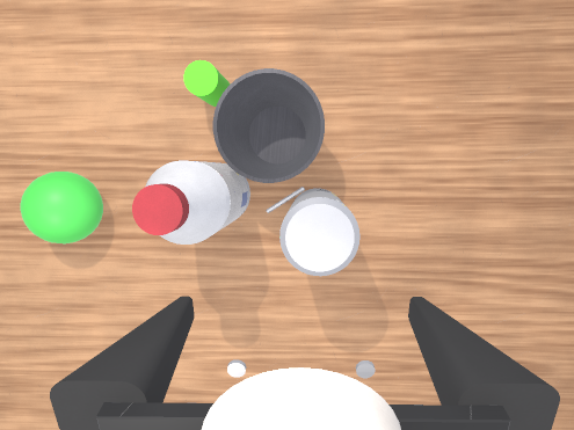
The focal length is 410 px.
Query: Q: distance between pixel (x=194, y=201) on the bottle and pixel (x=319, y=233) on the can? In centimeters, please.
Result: 8.3 cm.
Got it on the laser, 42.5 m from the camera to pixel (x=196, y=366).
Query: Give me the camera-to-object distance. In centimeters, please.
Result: It looks closer to 42.5 cm, so I'd double-check that 42.5 m.
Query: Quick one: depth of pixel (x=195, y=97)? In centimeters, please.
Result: 39.4 cm.
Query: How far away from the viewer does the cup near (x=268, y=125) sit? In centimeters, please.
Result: 38.9 cm.
